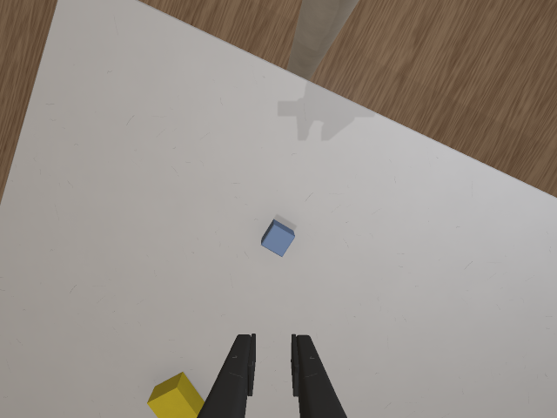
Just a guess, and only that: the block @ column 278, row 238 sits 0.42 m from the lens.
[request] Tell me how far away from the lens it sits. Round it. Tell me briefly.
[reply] 0.43 m or so.
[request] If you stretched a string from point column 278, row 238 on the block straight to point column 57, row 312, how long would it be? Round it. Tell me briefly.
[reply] About 0.35 m, straight-line.
